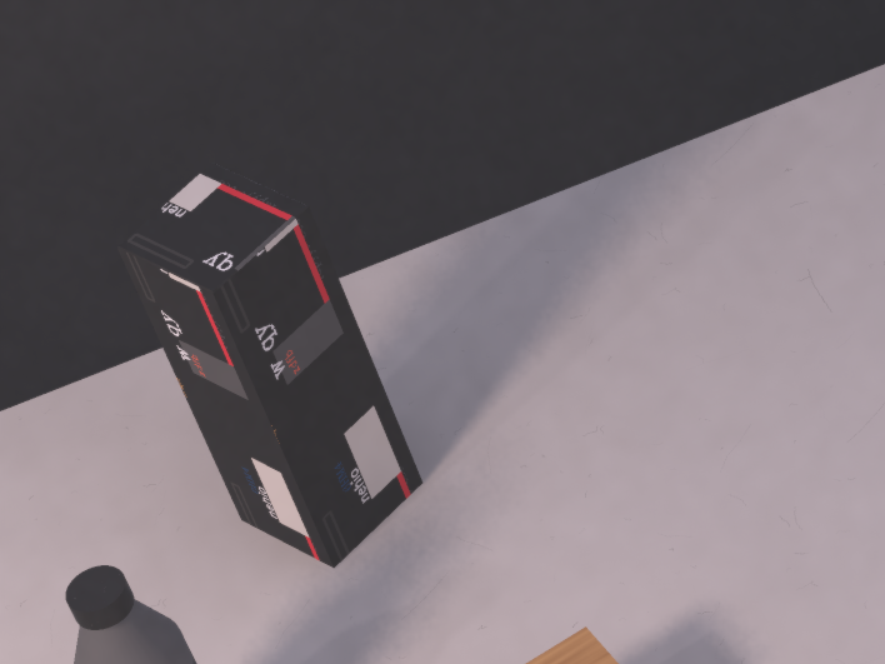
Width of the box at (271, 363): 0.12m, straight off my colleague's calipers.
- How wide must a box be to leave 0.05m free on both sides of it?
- 0.22m
